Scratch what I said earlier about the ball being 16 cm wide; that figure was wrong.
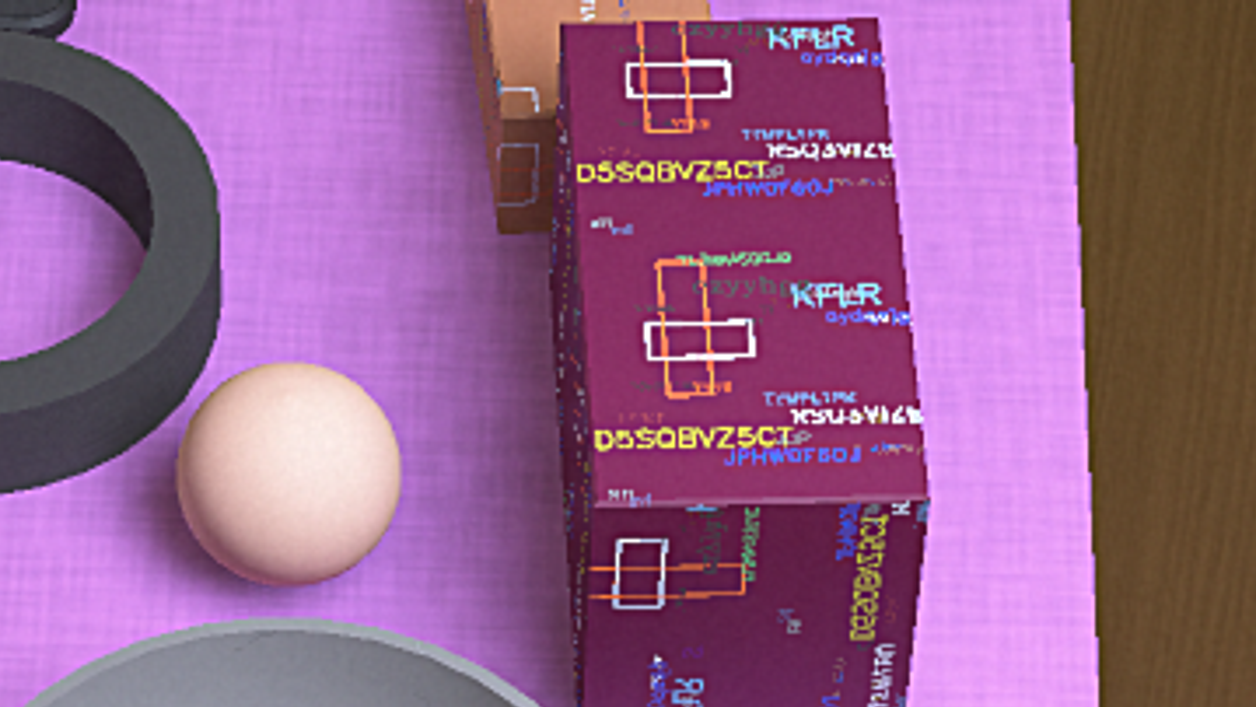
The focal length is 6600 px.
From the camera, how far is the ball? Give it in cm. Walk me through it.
True size ≈ 4.1 cm
Opposite edges: (209, 395), (365, 551)
Size in pixels = √((365 − 209)² + (551 − 395)²) = 221 px
Distance = focal length × true size / size in pixels = 6600 × 4.1 / 221 = 122.4 cm
